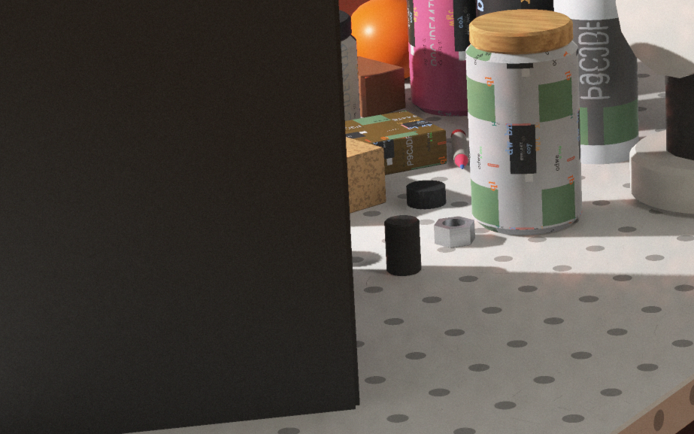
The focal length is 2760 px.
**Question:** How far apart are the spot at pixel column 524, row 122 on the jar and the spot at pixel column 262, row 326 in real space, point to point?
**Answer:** Approximately 36 cm

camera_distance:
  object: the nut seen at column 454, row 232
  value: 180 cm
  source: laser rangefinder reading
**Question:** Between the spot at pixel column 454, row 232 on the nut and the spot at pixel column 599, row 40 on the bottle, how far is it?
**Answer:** Approximately 22 cm

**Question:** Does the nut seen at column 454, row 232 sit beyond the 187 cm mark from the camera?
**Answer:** No

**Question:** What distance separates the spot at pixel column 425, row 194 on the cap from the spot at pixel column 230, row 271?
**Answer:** Approximately 39 cm

